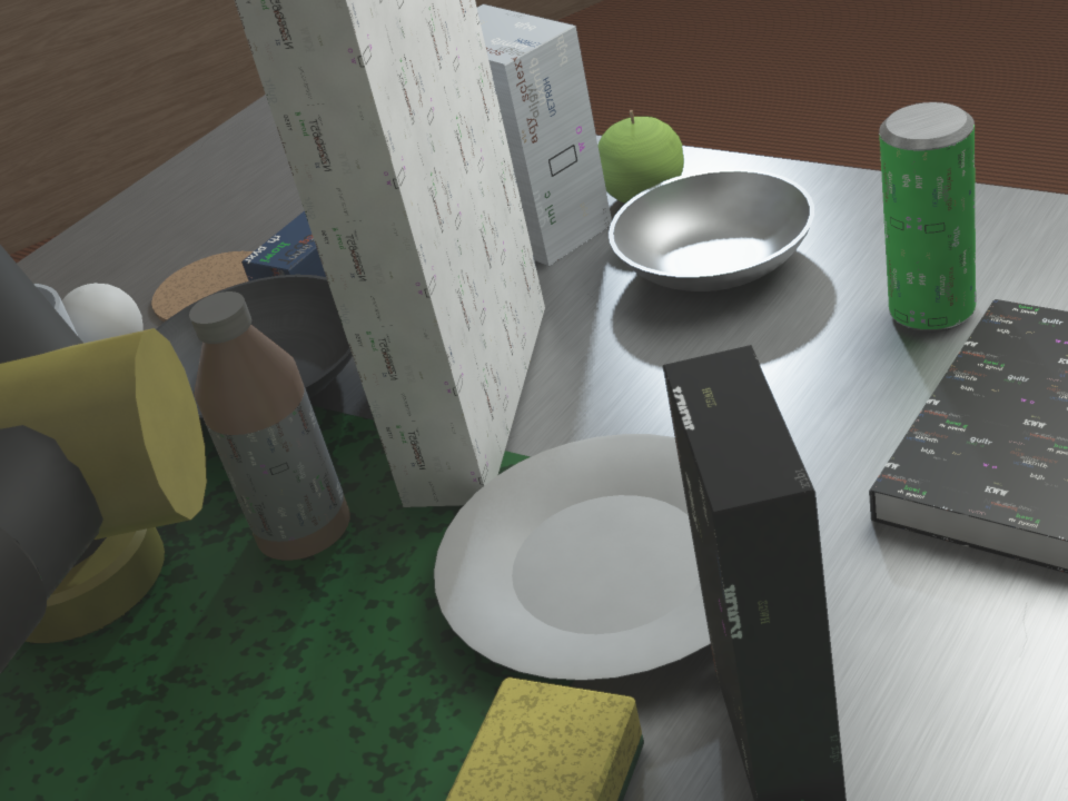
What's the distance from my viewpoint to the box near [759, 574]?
522 millimeters
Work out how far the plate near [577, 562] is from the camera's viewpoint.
760 millimeters
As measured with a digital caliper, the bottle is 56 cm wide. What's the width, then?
About 56 millimeters, going by the photo. Is 56 cm a typo?
